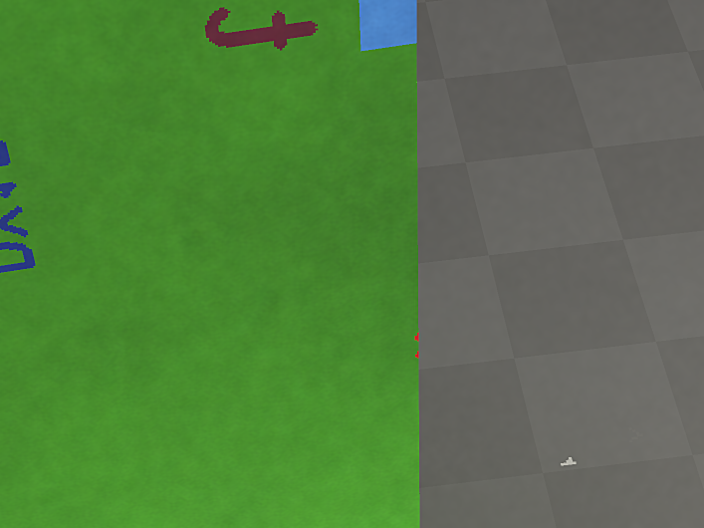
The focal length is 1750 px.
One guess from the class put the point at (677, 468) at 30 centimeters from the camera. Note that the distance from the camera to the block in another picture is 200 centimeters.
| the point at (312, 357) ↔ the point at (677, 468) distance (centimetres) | 16 |
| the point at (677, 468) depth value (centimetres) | 39 |
